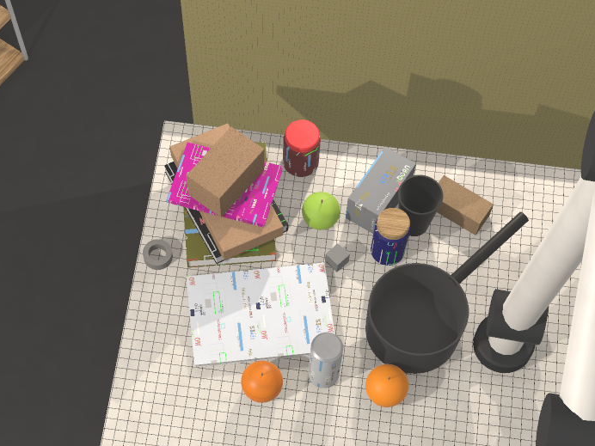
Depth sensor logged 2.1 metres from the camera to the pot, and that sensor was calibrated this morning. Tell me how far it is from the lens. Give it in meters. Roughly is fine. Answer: 2.1 metres.
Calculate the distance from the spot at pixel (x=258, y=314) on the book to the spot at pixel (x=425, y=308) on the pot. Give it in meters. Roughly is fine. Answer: 0.3 metres.
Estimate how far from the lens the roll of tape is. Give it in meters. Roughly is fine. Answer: 2.1 metres.
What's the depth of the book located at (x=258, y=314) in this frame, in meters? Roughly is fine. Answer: 2.1 metres.
